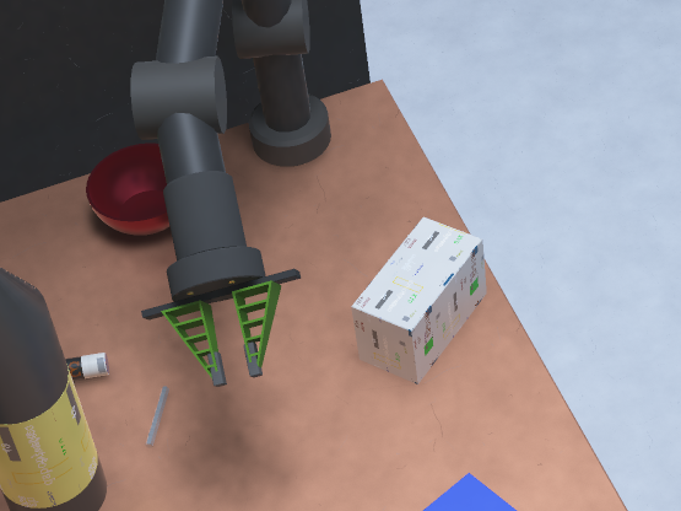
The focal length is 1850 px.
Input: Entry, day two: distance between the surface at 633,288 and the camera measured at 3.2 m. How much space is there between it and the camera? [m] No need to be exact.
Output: 3.2 m
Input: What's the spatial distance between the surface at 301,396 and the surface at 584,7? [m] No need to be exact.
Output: about 1.9 m
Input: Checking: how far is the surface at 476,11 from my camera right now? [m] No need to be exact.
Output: about 3.7 m
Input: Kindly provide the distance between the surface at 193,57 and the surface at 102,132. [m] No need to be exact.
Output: about 0.7 m
